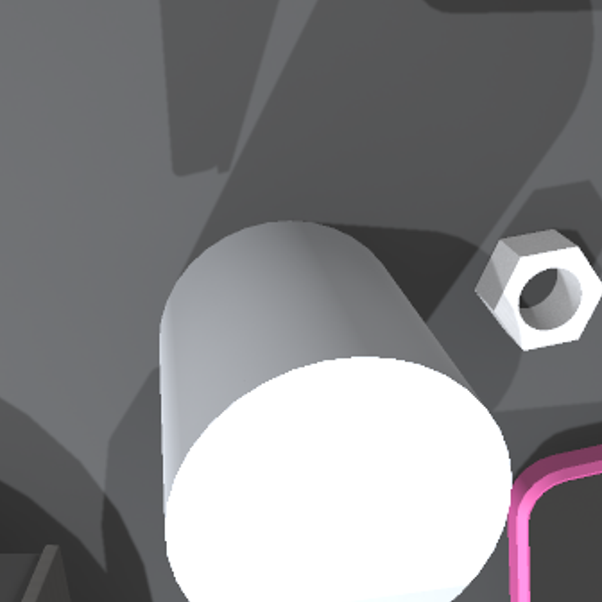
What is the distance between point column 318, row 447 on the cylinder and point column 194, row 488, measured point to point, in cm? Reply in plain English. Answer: It's about 1.6 cm.
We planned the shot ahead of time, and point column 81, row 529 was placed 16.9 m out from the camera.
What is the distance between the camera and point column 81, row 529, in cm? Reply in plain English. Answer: I think there's been a mix-up: it looks like 16.9 cm, not 16.9 m.
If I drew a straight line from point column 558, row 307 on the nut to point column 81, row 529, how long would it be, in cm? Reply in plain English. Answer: Looks like 10.3 cm.
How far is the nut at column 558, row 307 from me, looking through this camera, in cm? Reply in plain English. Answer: It's about 16.1 cm away.
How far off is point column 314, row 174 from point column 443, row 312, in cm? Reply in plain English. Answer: Around 3.9 cm.
